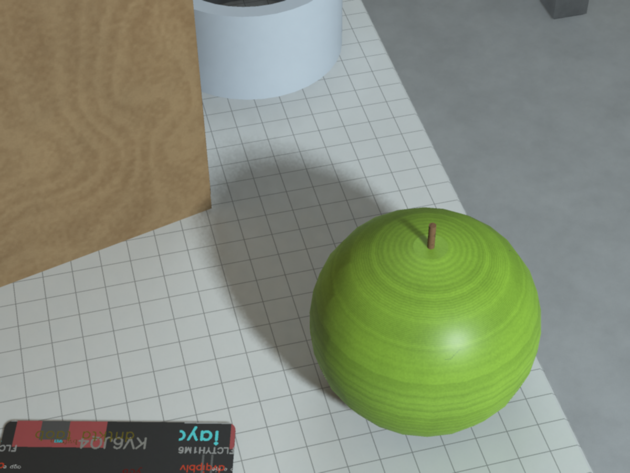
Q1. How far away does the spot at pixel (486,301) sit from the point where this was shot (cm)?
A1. 40.8

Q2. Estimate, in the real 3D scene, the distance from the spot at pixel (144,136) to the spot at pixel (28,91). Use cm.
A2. 5.7

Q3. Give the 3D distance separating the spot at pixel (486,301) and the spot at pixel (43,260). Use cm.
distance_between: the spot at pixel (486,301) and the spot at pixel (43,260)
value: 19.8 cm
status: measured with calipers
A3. 19.8

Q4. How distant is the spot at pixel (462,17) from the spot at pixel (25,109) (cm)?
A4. 144.2

